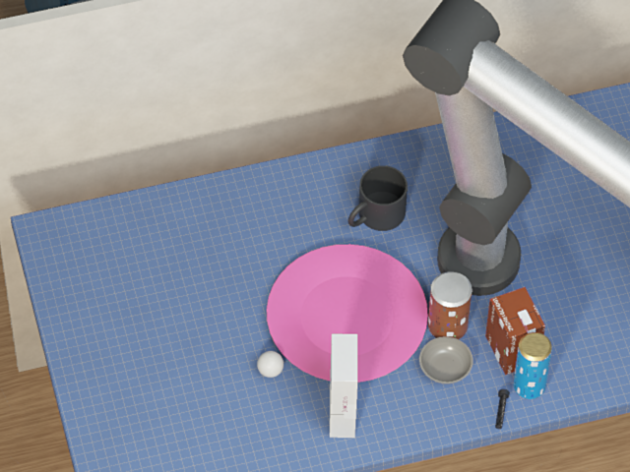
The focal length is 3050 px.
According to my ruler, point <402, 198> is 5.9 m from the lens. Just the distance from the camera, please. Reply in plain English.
Measured from the camera, point <402, 198> is 5.9 m away.
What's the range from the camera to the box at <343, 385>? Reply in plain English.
Measured from the camera, the box at <343, 385> is 5.56 m away.
